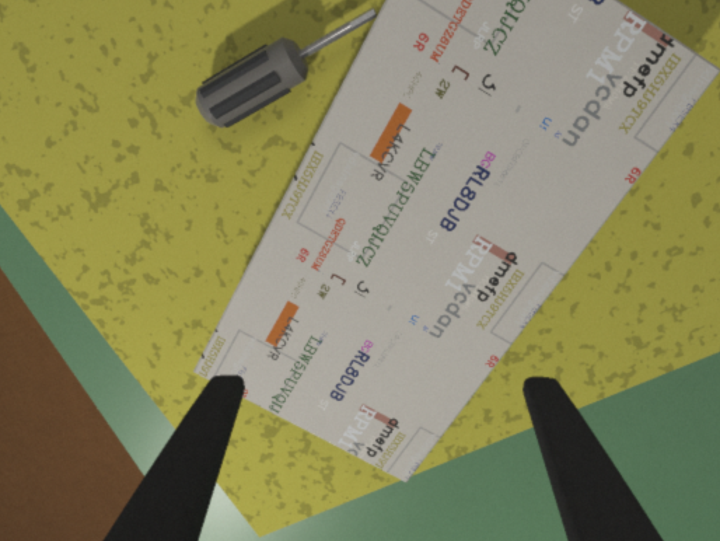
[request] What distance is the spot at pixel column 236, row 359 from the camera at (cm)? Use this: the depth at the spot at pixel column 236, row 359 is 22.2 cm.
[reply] 22.2 cm
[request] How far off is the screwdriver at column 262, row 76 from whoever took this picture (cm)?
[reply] approximately 20.3 cm
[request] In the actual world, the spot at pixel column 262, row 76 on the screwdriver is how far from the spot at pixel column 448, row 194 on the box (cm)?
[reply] approximately 8.1 cm
